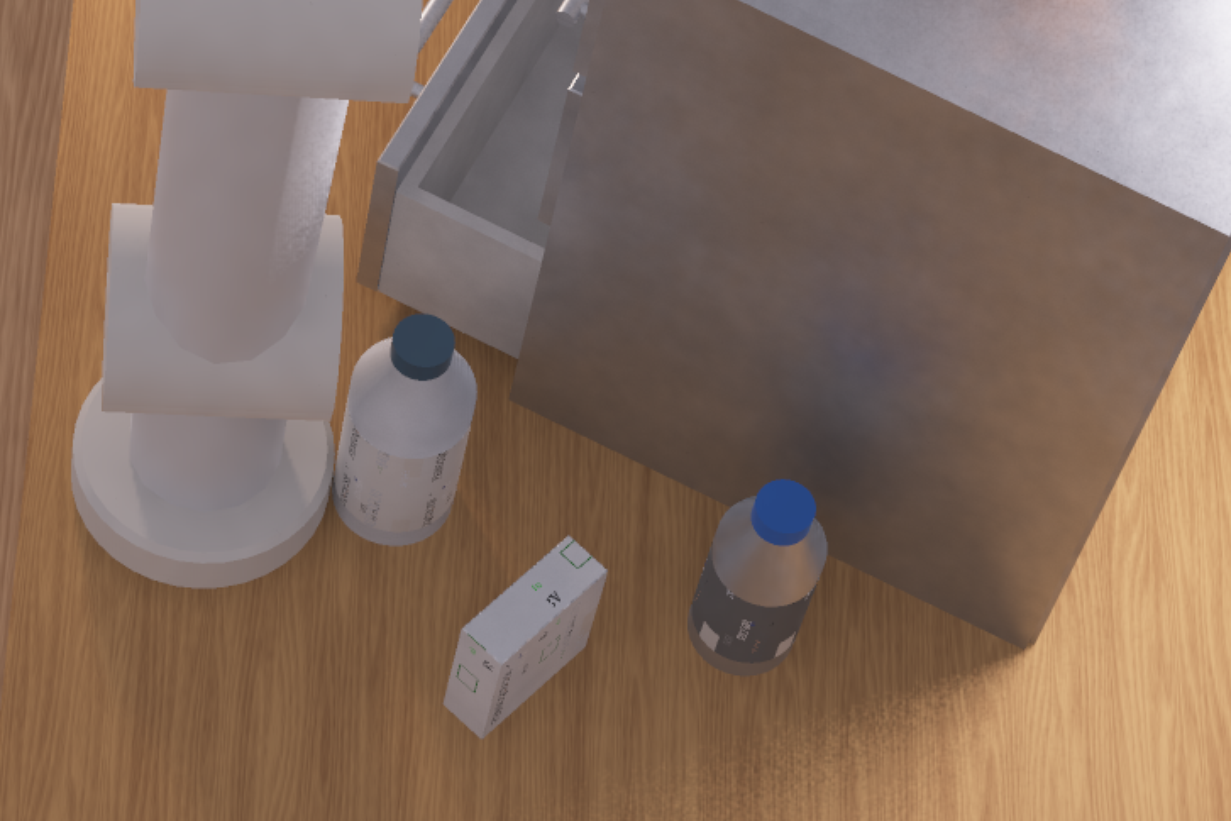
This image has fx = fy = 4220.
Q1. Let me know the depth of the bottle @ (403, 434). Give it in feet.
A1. 6.7

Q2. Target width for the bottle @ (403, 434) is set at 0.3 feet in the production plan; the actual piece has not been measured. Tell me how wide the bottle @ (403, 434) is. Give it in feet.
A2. 0.2

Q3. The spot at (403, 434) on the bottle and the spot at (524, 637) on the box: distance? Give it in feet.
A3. 0.4

